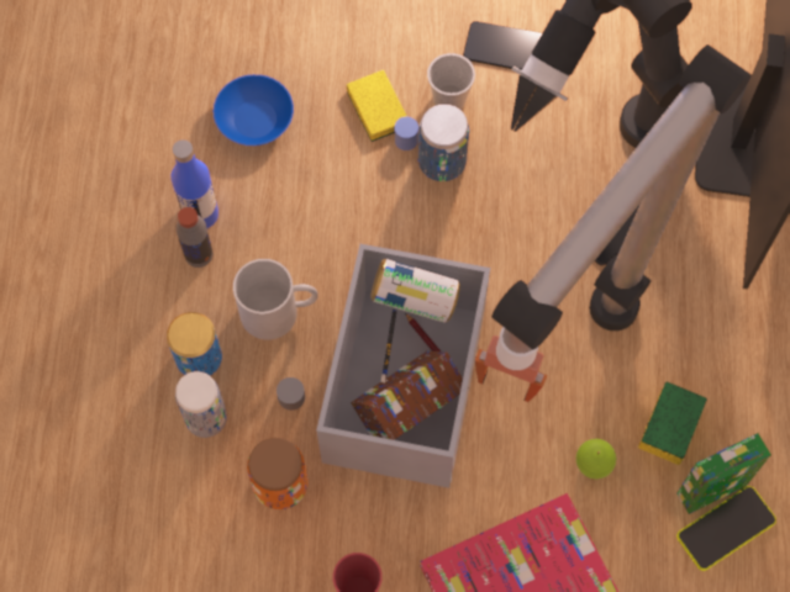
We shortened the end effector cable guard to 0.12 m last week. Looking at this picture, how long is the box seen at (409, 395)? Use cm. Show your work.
Depth ≈ 233.0 cm
Opposite edges: (364, 426), (454, 365)
Apparent size = √((454 - 364)² + (426 - 365)²) = 109 px
Focal length ≈ 1570 px
True size = depth · apparent size / focal length = 233.0 · 109 / 1570 = 16.2 cm
